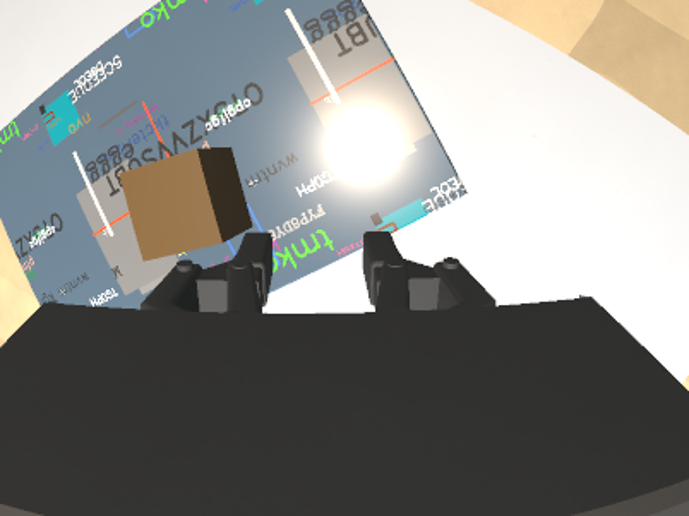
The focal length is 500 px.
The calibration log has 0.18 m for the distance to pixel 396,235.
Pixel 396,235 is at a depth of 0.18 m.
